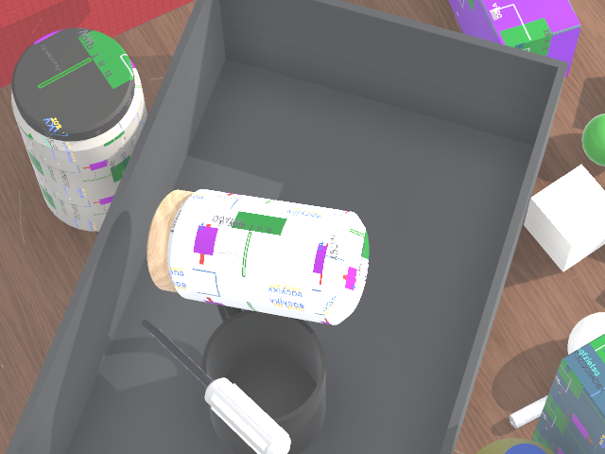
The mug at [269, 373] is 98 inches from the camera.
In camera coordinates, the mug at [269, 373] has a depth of 98 inches.
